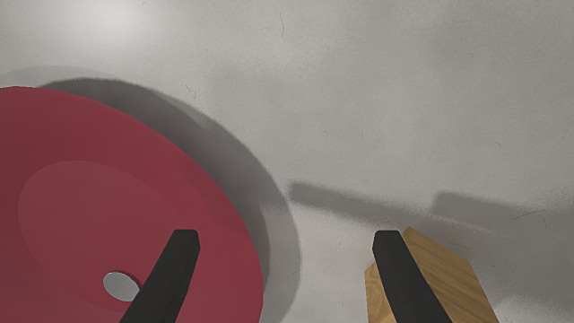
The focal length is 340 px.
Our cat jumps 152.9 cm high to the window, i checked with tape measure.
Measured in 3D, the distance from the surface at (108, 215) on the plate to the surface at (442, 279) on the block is 16.2 cm.
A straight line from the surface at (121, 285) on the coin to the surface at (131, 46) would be 13.5 cm long.
